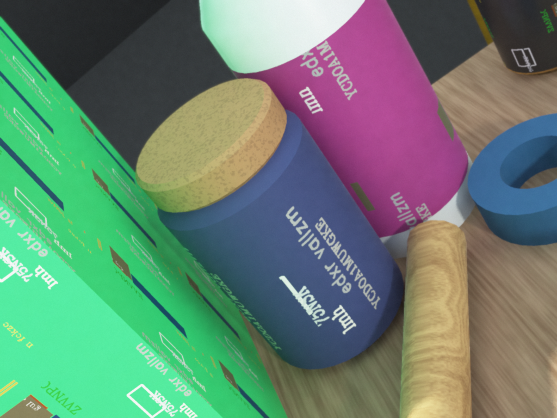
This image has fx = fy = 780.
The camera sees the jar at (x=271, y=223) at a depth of 11.1 inches.
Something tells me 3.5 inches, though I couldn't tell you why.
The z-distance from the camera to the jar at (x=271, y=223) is 11.1 inches.
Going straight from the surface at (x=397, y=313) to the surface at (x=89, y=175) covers 5.6 inches.
